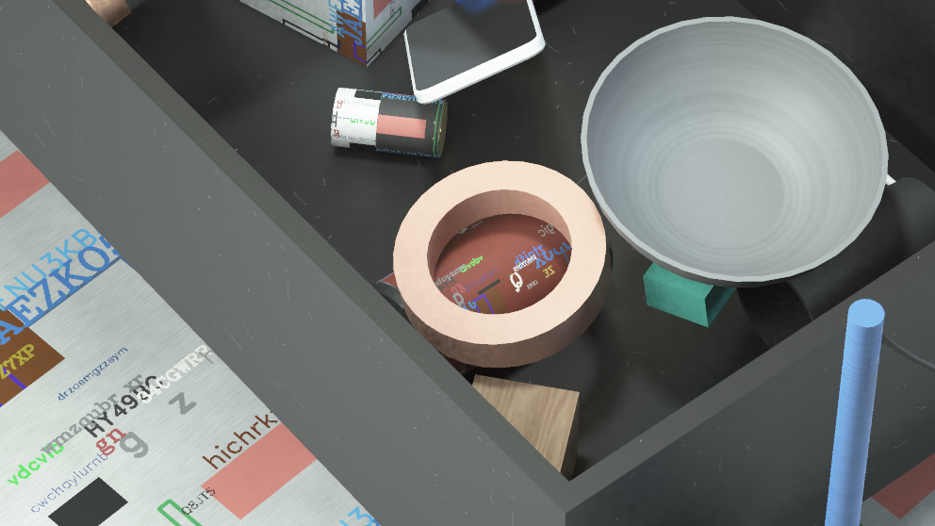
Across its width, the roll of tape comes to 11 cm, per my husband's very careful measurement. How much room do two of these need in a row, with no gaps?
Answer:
It works out to 22 cm.
